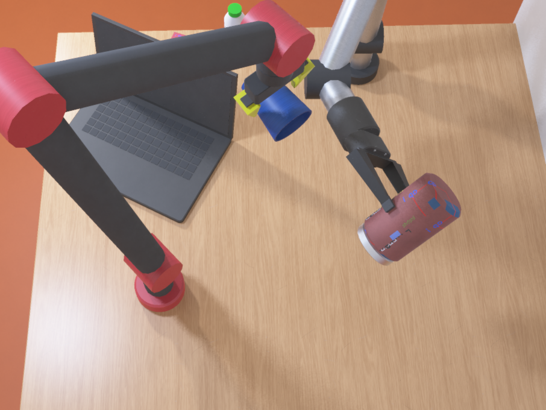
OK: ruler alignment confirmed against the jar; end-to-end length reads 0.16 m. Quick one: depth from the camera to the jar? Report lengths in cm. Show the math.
Physical span ≈ 16.0 cm, as given
Edge pixels: (366, 251), (450, 188)
Apparent span = √((450 - 366)² + (251 - 188)²) = 105 px
Focal length ≈ 820 px
Distance = focal length · physical span / apparent span = 820 · 16.0 / 105 = 125.0 cm
